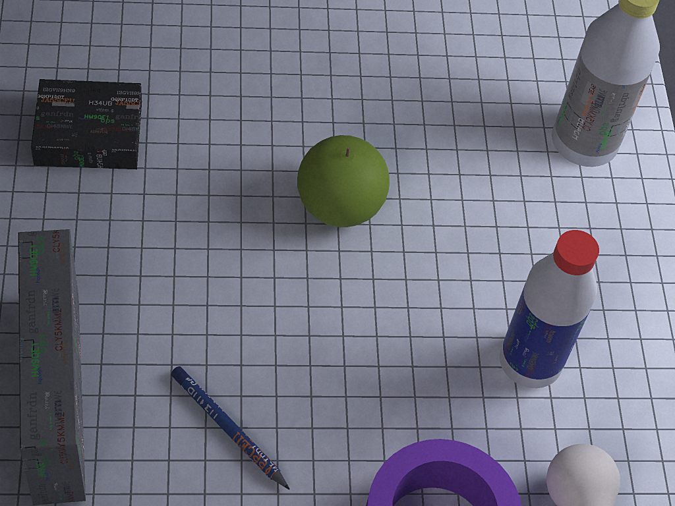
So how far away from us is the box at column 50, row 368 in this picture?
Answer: It's roughly 0.977 meters from the lens.
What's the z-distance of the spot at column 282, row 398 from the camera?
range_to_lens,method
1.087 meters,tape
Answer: 1.087 meters from the camera.
